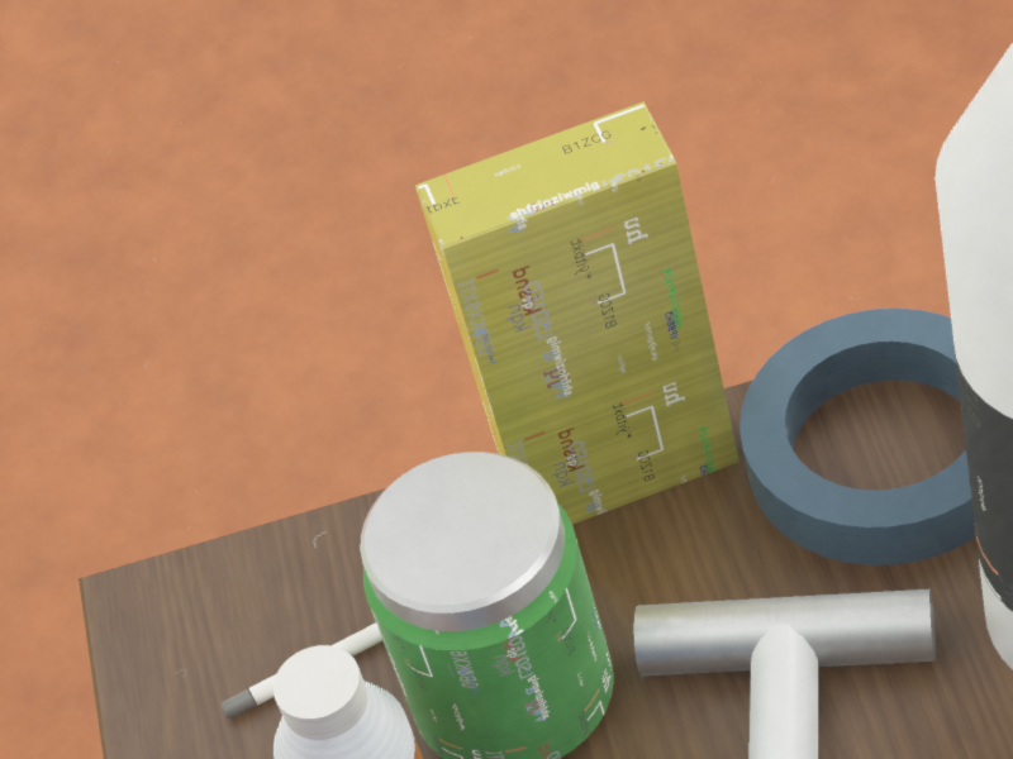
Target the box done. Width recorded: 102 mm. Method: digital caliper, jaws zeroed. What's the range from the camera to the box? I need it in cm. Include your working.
Real size ≈ 10.2 cm (your figure)
Endpoints: (468, 356), (701, 284)
Size in the image = sqrt((701 - 468)^2 + (356 - 284)^2) = 244 px
Focal length ≈ 2810 px
Distance = focal length * real size / size in the image = 2810 * 10.2 / 244 = 117.5 cm
